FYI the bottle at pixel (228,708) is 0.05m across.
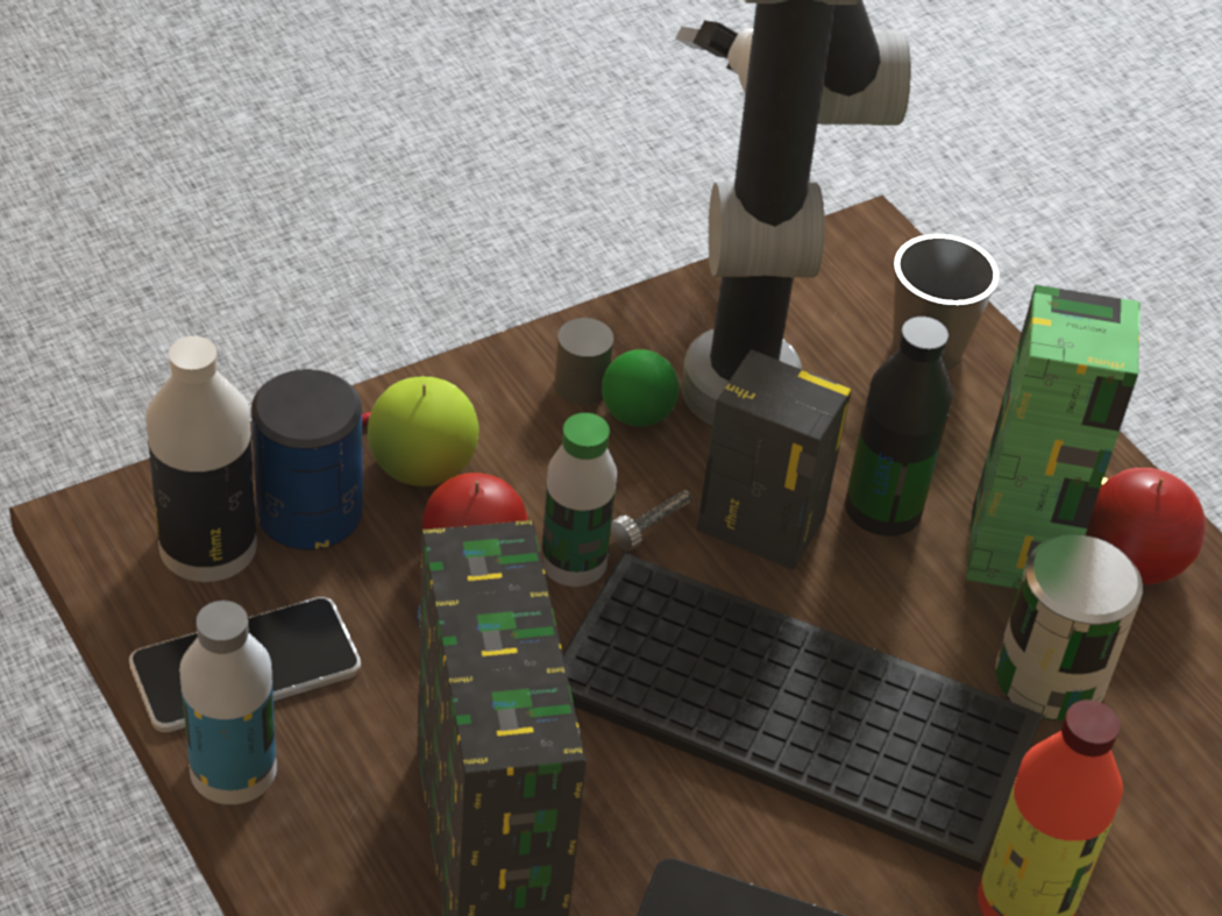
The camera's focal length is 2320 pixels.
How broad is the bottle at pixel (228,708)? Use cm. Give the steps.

True size = 5.0 cm (from the question)
Answer: 5.0 cm
